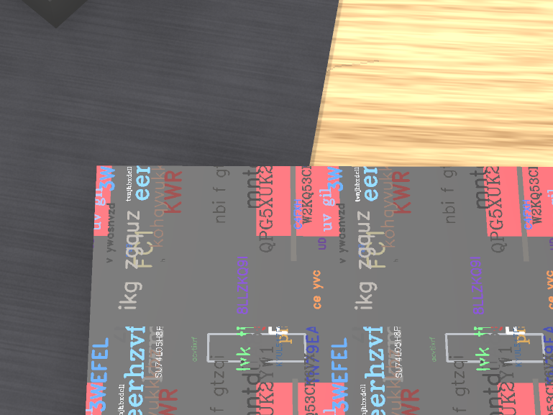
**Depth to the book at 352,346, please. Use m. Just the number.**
0.546

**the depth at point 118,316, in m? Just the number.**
0.549

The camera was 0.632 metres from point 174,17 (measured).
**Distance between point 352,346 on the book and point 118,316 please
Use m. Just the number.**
0.087

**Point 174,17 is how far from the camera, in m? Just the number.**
0.632

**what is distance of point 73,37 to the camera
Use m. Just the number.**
0.627

